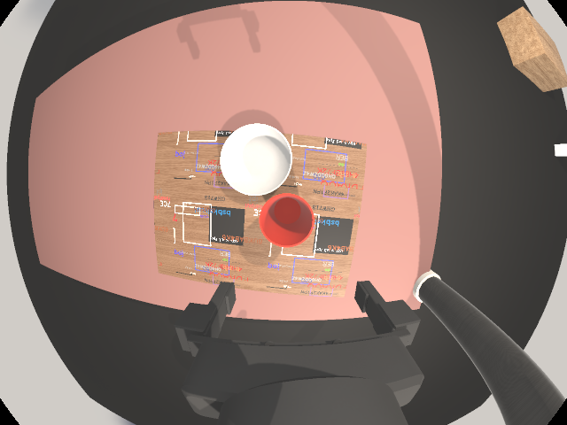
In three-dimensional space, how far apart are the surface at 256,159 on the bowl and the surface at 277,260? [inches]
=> 9 inches
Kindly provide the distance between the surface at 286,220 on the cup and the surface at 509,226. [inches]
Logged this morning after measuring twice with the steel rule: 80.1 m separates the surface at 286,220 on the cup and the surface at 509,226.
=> It looks closer to 80.1 inches, so I'd double-check that 80.1 m.
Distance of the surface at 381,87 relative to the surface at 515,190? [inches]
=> 73 inches
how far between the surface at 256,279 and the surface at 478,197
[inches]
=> 61.8 inches
